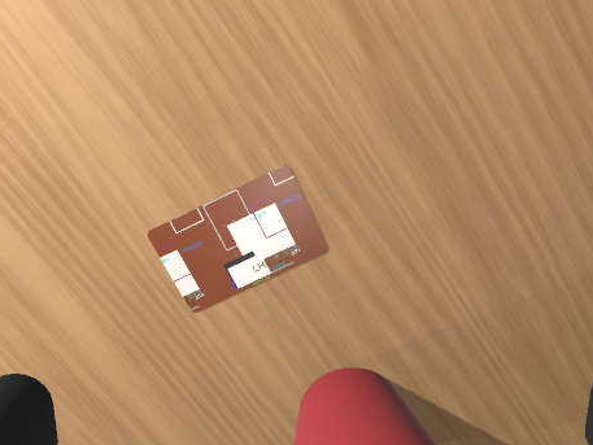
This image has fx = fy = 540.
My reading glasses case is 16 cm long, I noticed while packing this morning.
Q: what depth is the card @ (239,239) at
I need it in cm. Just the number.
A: 29.6
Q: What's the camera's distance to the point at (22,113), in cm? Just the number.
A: 27.3
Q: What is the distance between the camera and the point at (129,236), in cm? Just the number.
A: 29.3
